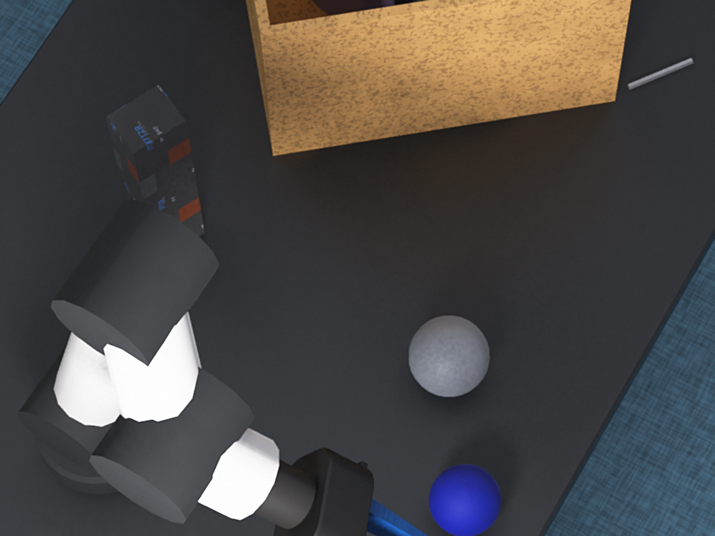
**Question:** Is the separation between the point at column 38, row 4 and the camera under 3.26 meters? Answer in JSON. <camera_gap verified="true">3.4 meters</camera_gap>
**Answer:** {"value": false}

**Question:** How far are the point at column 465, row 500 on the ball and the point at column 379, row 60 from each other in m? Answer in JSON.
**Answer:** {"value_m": 0.39}

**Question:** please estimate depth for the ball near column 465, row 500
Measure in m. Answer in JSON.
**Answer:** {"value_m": 2.34}

